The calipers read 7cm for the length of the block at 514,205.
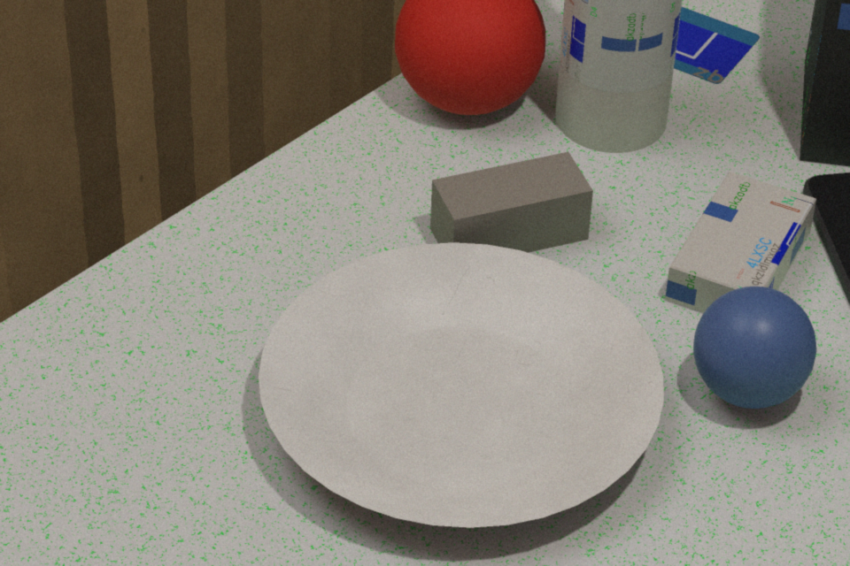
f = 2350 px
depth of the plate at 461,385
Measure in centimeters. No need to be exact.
93cm
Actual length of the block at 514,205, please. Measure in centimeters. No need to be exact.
7cm
